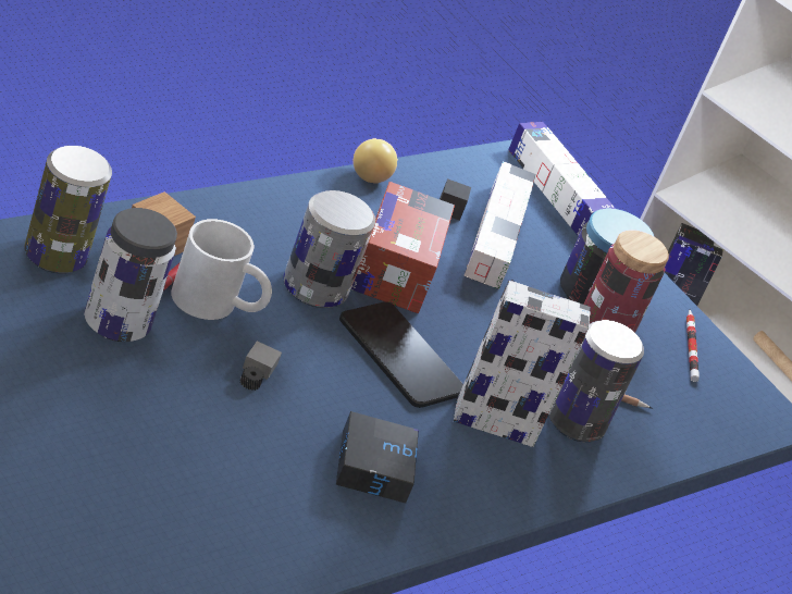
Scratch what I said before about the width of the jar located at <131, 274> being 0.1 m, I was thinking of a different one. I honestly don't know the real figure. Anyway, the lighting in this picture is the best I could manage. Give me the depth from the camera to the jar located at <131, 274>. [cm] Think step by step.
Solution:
Actual span ~ 6.7 cm
Opposite edges: (98, 265), (164, 284)
Span in the image = sqrt((164 - 98)**2 + (284 - 265)**2) = 69 px
Focal length ~ 2030 px
Depth = focal length * actual span / span in the image = 2030 * 6.7 / 69 = 197.1 cm
